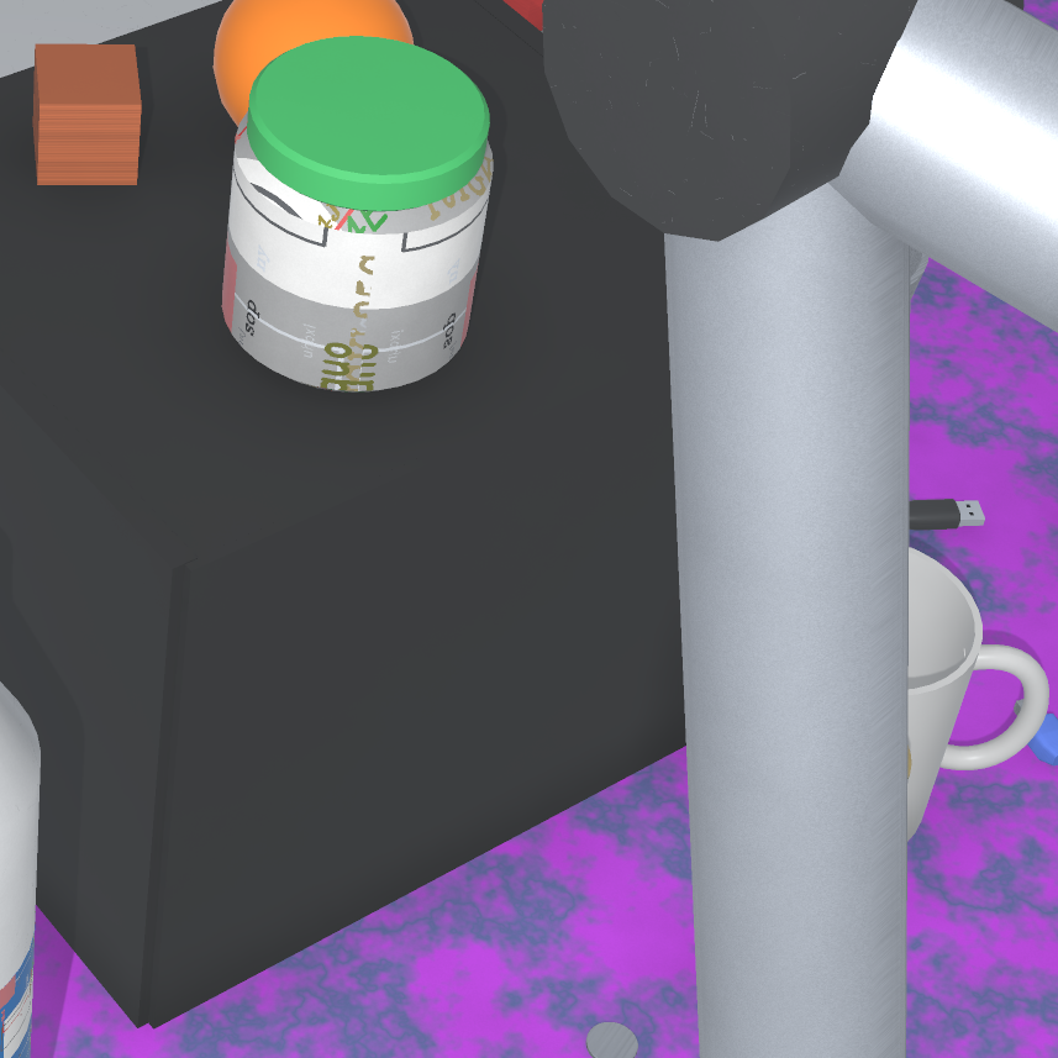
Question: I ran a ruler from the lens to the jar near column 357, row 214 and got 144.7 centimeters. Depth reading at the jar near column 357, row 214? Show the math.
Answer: Depth = 144.7 cm (from the question)
No estimate is needed, so the answer is 144.7 cm.
